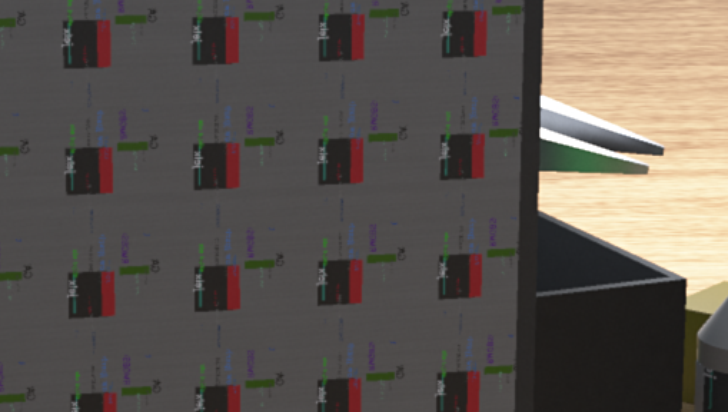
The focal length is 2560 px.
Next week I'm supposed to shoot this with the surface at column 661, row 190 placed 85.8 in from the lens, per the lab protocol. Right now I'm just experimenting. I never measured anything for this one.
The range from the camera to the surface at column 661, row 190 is 93.3 in.
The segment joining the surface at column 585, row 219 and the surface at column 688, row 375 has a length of 20.7 in.
